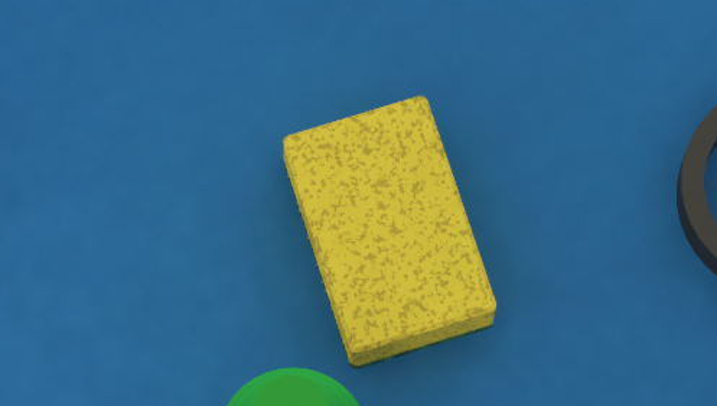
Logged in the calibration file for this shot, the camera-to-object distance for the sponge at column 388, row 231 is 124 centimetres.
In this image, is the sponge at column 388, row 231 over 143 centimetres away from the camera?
no
